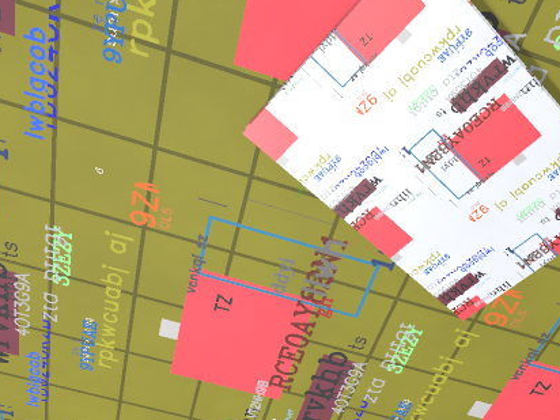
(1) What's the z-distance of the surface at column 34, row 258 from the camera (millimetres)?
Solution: 351
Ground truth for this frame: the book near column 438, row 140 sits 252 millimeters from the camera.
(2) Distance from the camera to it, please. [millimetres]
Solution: 252
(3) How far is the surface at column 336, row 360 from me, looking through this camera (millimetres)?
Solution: 341
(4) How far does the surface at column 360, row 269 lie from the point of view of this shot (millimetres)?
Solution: 304
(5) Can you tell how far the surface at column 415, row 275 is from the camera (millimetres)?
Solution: 291
